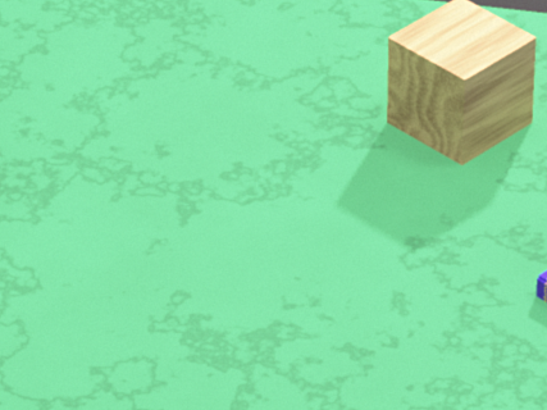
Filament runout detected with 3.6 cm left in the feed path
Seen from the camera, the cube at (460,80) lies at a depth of 154 cm.
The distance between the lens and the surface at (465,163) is 156 cm.
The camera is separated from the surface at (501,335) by 147 cm.
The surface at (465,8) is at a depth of 157 cm.
